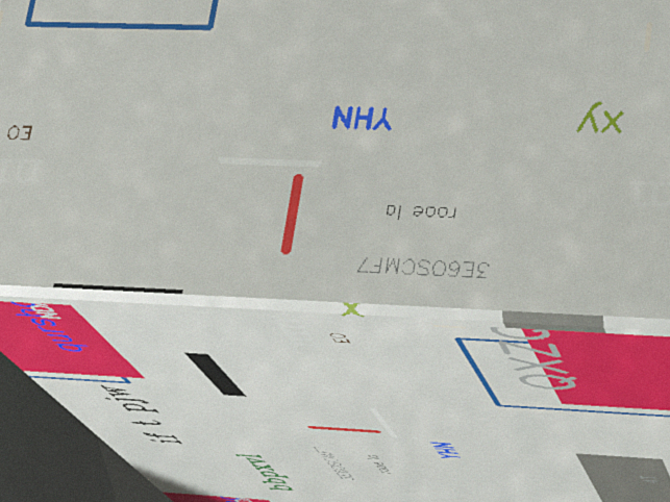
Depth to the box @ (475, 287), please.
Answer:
About 0.208 m.
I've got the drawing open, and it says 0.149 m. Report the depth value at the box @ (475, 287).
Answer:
The depth is 0.149 m.
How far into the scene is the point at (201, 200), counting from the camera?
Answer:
0.157 m from the camera.
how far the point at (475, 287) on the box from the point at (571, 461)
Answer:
It comes to 0.031 m.
